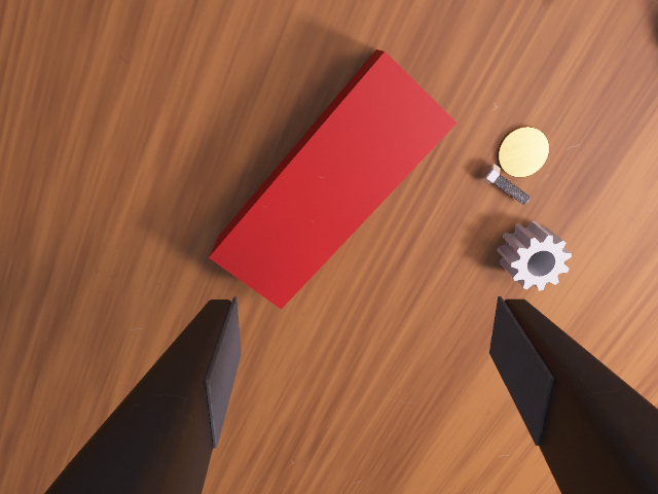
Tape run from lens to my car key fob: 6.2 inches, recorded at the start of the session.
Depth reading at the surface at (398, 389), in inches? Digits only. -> 10.6
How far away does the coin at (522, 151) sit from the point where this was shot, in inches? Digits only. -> 8.6
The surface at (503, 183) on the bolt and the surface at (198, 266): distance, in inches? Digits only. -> 5.6
